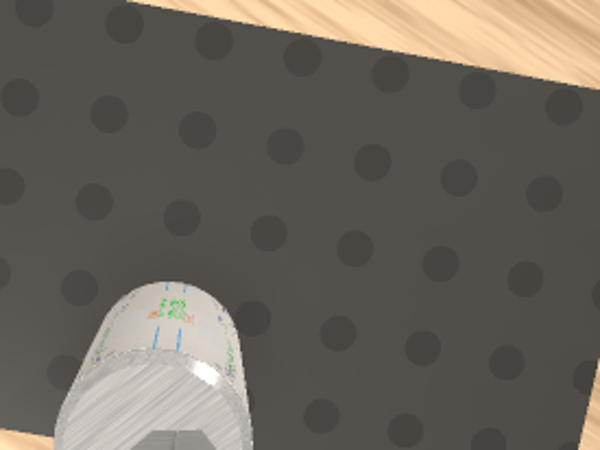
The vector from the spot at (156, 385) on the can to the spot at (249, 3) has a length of 19cm.
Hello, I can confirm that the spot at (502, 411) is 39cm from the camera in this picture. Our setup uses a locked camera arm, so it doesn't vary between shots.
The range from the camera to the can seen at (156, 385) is 25cm.
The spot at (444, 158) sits 36cm from the camera.
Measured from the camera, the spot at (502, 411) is 39cm away.
